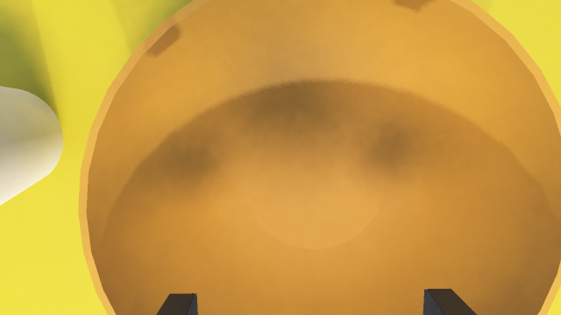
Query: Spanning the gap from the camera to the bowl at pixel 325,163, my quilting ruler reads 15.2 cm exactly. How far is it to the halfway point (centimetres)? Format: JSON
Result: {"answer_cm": 7.6}
